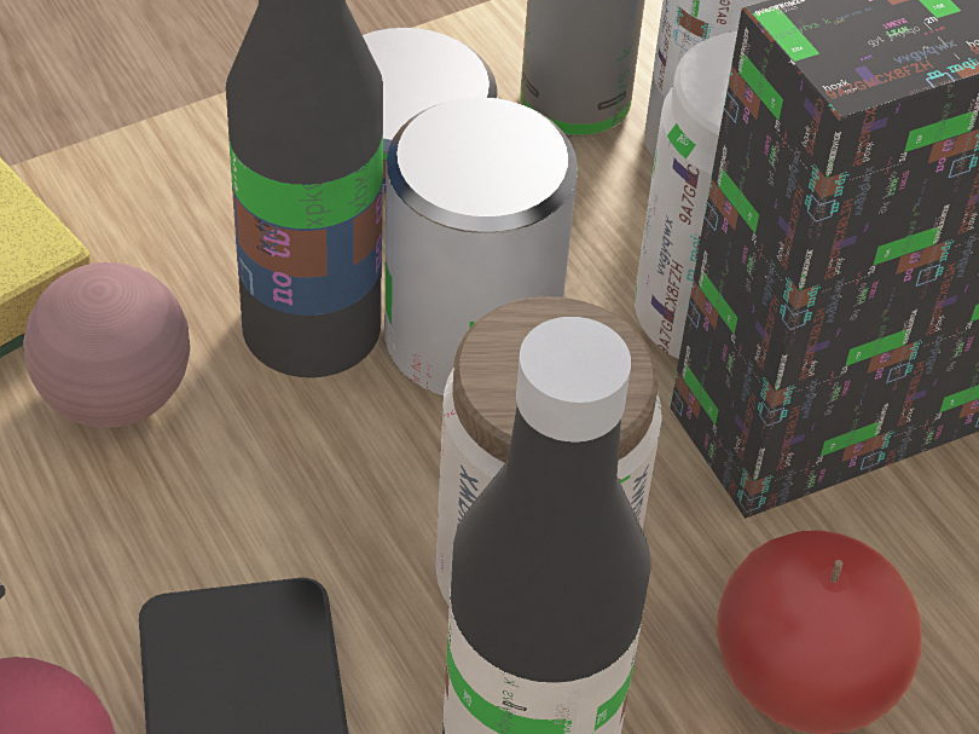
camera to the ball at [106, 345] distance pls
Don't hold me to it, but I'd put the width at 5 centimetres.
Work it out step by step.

Real span ~ 6.5 cm
Edges: (24, 345), (189, 345)
Span in pixels = 189 - 24 = 165 px
Focal length ~ 1950 px
Depth = focal length * real span / span in pixels = 1950 * 6.5 / 165 = 76.8 cm
